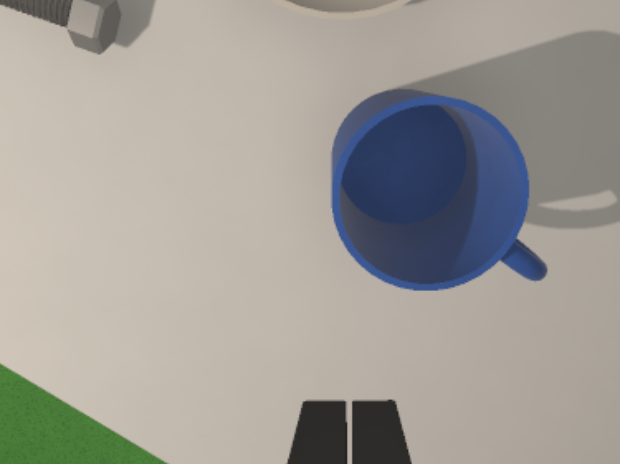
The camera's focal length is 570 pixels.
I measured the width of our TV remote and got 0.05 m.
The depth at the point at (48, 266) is 0.32 m.
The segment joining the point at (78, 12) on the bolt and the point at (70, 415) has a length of 1.09 m.
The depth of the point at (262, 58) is 0.29 m.
